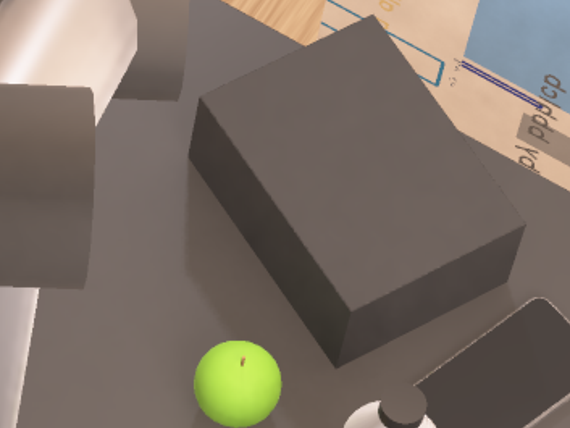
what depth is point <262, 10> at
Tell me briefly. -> The camera sees point <262, 10> at a depth of 421 centimeters.
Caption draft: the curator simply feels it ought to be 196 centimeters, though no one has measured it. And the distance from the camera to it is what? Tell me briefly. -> The range from the camera to point <262, 10> is 421 centimeters.
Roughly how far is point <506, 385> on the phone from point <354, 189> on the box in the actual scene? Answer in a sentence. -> Taking depth into account, point <506, 385> on the phone and point <354, 189> on the box are 17 centimeters apart.
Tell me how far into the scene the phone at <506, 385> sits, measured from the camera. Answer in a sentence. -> Along the camera's viewing axis, the phone at <506, 385> is 315 centimeters out.
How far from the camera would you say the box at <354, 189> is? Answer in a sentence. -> The range from the camera to the box at <354, 189> is 313 centimeters.
